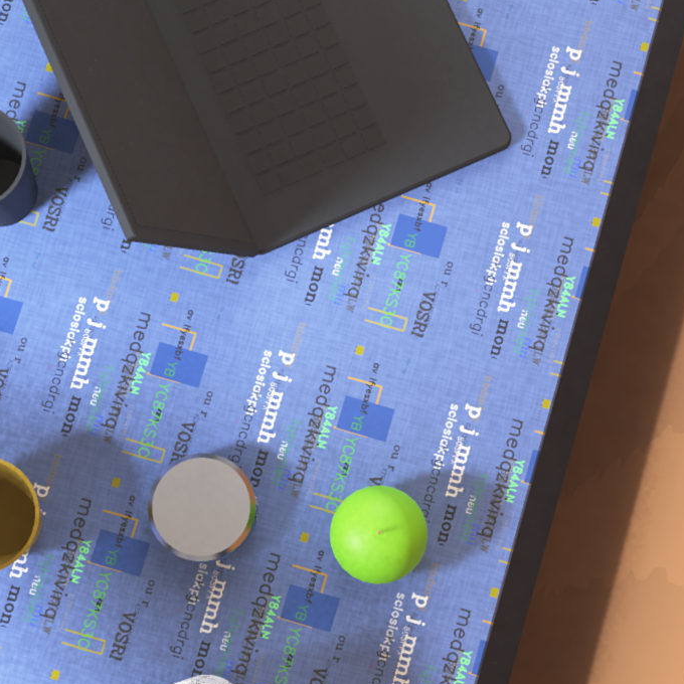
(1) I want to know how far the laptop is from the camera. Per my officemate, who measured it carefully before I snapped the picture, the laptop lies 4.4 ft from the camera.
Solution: 4.4 ft
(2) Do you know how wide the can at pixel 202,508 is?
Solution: approximately 0.3 ft
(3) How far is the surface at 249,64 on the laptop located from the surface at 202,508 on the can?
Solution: approximately 1.2 ft
